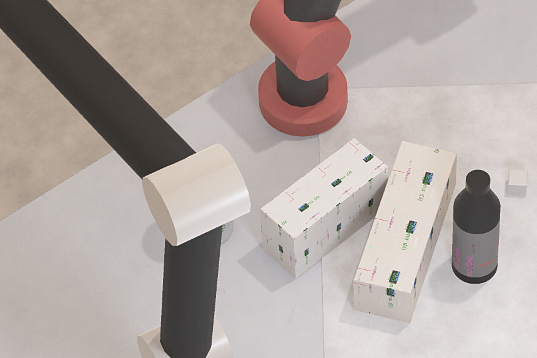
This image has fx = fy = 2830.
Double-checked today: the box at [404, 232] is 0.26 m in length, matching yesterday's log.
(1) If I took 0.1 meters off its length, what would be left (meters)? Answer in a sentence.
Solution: That would be 0.16 meters.
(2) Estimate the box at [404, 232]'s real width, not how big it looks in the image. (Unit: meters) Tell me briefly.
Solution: 0.1 meters
